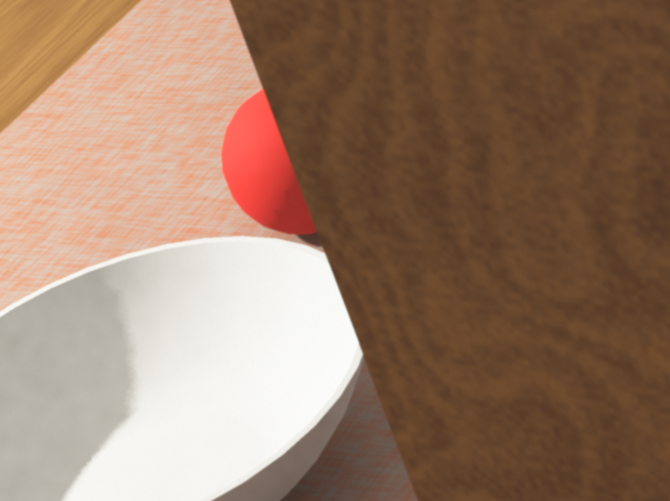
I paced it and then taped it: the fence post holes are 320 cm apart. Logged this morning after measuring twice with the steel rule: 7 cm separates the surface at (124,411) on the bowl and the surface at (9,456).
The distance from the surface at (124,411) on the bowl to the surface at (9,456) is 7 cm.
